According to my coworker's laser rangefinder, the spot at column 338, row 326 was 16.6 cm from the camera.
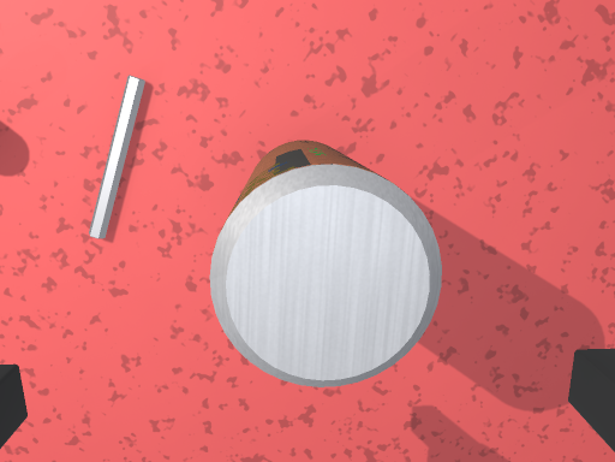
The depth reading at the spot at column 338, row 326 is 16.6 cm.
